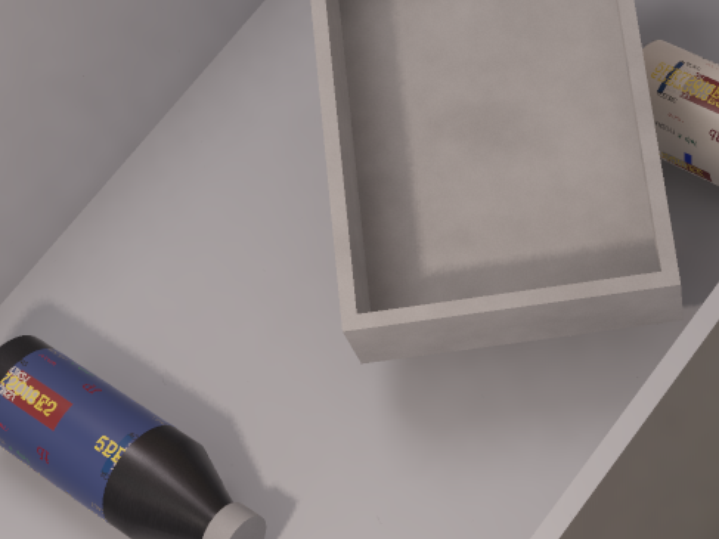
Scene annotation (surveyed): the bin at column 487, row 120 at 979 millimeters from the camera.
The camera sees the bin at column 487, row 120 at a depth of 979 millimeters.
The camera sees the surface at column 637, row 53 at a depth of 924 millimeters.
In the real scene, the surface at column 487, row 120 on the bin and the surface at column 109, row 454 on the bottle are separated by 243 millimeters, point to point.
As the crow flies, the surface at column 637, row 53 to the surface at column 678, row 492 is 216 millimeters.
